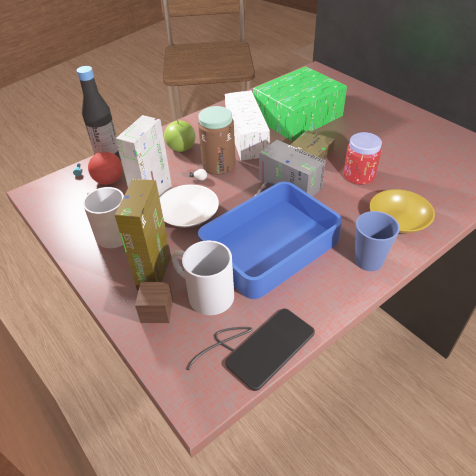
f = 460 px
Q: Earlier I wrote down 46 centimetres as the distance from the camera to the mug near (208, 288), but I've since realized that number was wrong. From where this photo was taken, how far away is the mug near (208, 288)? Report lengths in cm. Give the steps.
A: Actual size ~ 8.0 cm
Endpoints: (186, 286), (232, 269)
Size in pixels = sqrt((232 - 186)**2 + (286 - 269)**2) = 49 px
Depth = focal length * actual size / size in pixels = 460 * 8.0 / 49 = 75.1 cm
